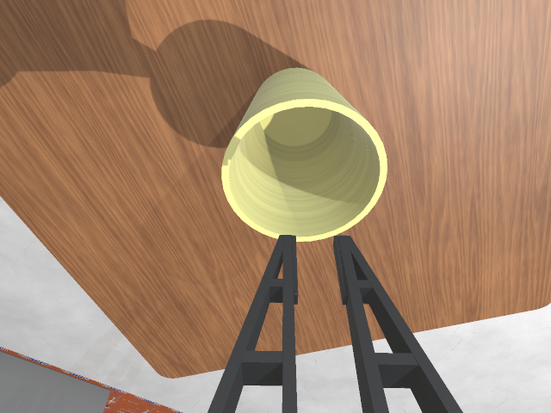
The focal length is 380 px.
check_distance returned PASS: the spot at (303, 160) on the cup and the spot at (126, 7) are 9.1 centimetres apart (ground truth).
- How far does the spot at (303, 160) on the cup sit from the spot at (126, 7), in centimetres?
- 9.1 centimetres
